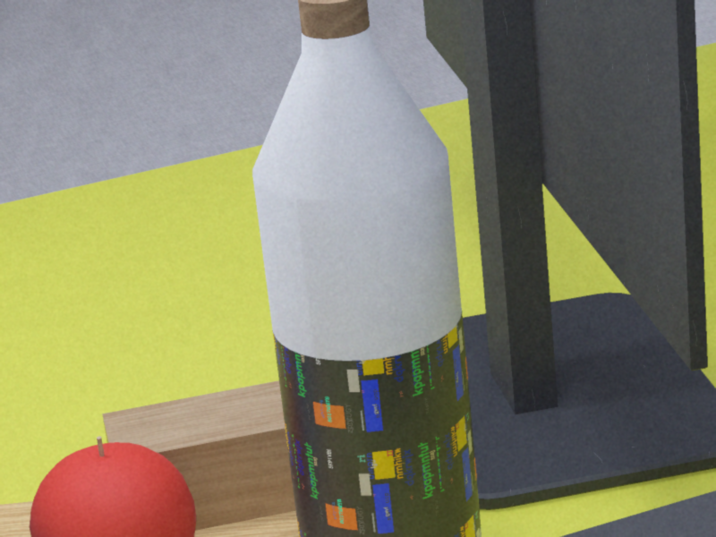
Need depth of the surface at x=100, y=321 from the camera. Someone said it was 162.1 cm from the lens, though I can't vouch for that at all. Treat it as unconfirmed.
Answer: about 138.3 cm
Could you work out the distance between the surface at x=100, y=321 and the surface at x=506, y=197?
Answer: about 35.8 cm
